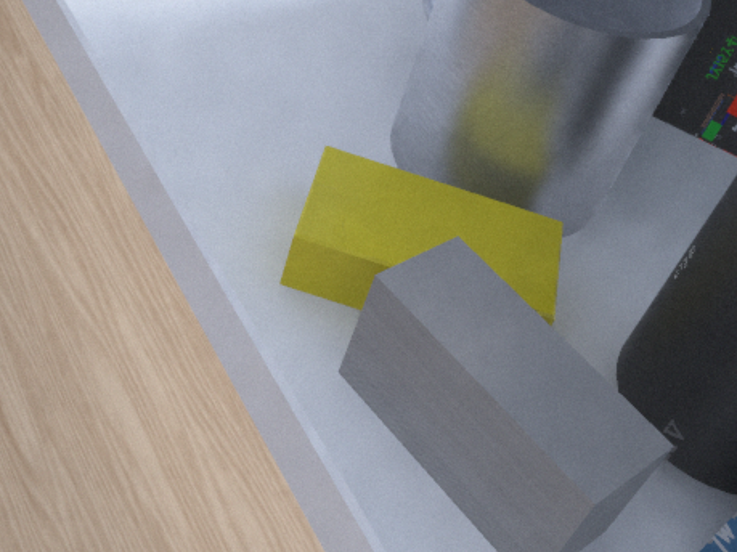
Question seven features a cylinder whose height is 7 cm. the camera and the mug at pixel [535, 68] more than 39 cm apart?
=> No
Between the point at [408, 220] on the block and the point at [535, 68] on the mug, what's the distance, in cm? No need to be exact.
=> 6
